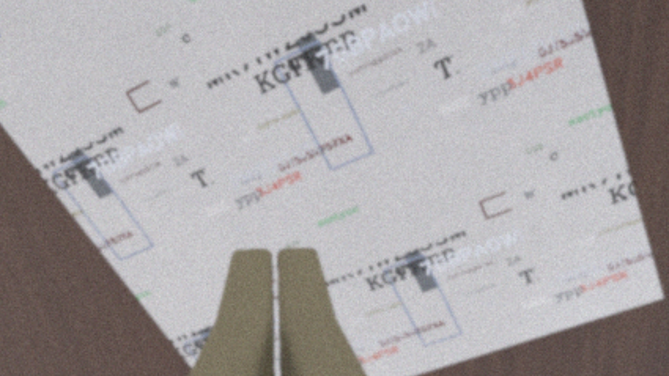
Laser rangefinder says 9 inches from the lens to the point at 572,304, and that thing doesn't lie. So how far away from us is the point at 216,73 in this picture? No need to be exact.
7 inches
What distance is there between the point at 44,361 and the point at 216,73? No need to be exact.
6 inches
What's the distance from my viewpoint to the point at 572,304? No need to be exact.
9 inches
